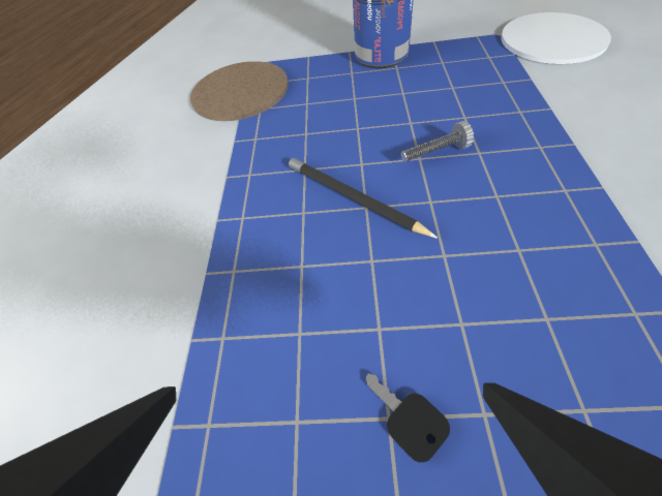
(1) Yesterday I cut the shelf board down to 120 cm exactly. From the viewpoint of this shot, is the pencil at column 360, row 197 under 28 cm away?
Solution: yep
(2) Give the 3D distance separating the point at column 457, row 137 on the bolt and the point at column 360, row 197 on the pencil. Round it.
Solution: 9 cm
